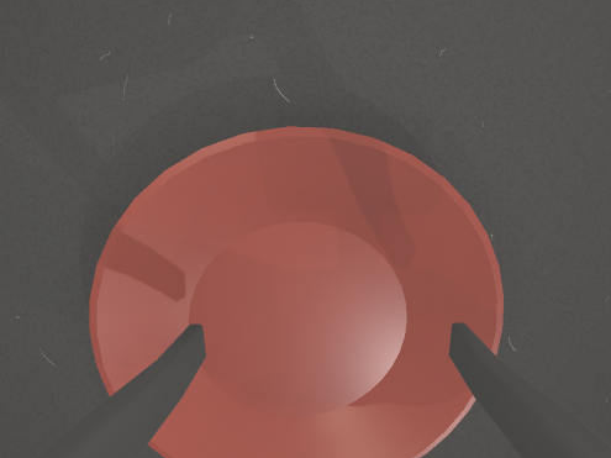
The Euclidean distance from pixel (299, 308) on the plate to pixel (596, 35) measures 0.184 m.
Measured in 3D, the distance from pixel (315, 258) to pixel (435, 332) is 0.059 m.
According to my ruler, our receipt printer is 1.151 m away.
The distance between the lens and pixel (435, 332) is 0.165 m.
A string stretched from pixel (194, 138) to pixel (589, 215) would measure 0.179 m.
